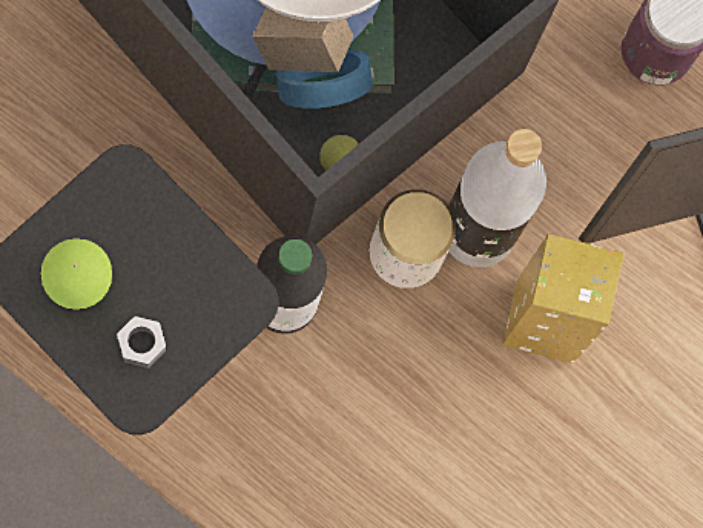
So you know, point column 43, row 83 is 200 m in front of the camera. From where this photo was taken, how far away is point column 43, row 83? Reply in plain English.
About 2.28 m, going by the photo. Is 200 m a typo?

